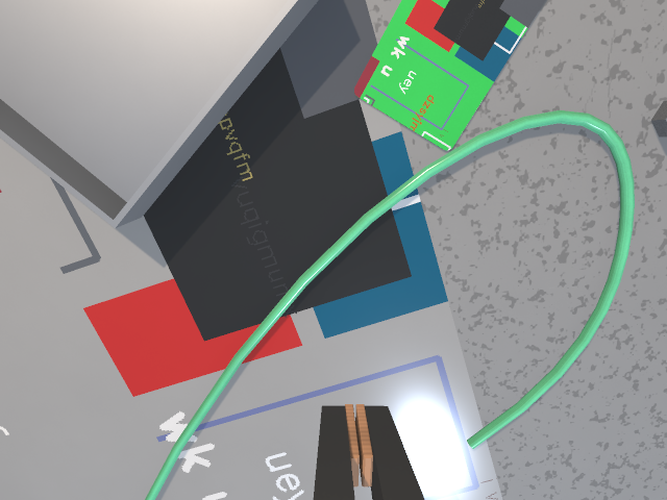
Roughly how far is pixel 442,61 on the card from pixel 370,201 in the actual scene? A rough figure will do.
0.07 meters

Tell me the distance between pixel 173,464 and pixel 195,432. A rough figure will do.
0.02 meters

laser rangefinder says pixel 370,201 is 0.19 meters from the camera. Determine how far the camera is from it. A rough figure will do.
0.19 meters

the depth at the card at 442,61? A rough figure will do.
0.17 meters

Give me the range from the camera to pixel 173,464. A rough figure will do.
0.23 meters

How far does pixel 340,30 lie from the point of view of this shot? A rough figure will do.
0.17 meters

